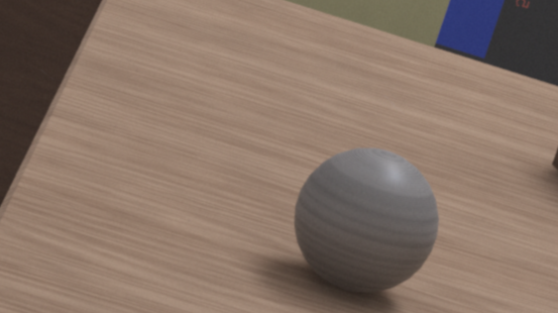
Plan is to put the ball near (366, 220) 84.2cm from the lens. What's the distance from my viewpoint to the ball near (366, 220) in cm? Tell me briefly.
Maybe 63.3 cm.

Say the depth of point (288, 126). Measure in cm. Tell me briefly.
Point (288, 126) sits about 80.9 cm away.

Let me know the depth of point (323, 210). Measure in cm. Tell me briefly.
I'd say 63.7 cm.

